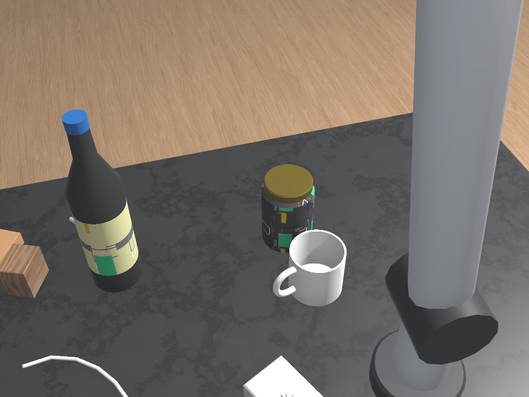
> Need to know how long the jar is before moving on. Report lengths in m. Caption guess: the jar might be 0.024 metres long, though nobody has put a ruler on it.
0.141
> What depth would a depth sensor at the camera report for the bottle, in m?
0.802
